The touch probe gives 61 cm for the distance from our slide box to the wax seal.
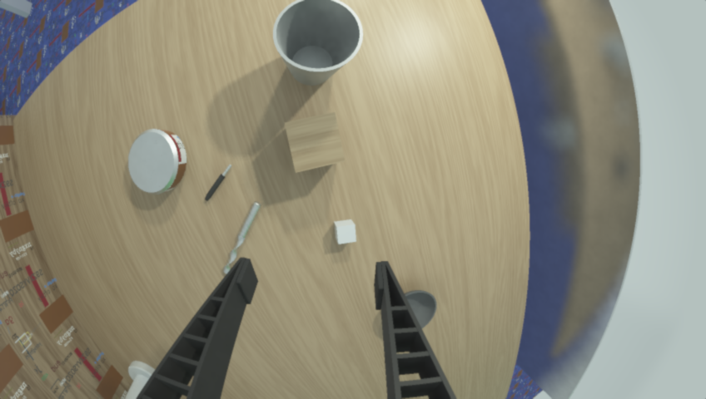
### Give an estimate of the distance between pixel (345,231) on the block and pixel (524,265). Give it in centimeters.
42.7 cm.

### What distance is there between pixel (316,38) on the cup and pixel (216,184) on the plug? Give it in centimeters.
22.5 cm.

